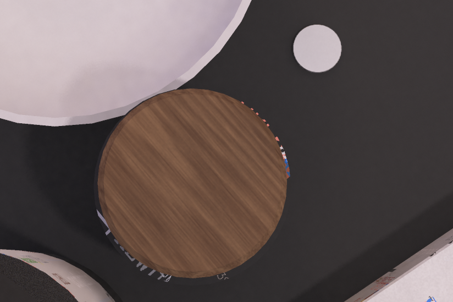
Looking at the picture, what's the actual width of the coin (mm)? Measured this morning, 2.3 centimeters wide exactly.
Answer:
23
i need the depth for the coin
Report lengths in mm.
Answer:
627
